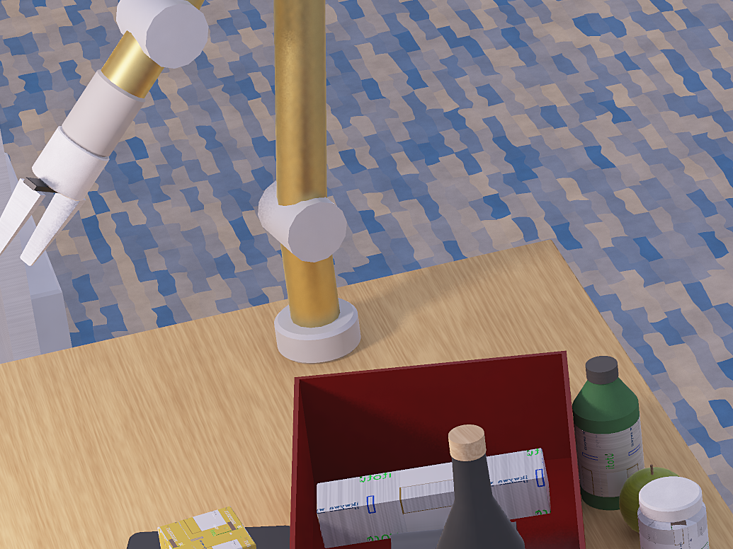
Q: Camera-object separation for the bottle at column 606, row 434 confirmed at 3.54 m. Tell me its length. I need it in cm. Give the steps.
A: Distance from the camera: about 354.0 cm, as given
Endpoints: (600, 355), (615, 509)
Size in the image = sqrt((615 - 600)^2 + (509 - 355)^2) = 155 px
Focal length: about 3790 px
Actual size = distance from the camera * size in the image / focal length = 354.0 * 155 / 3790 = 14.5 cm
